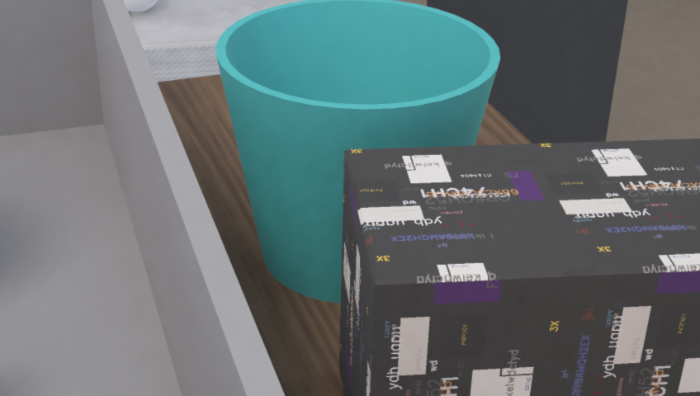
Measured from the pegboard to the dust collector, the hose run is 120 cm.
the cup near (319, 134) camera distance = 31.3 cm
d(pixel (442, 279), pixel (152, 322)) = 13.2 cm
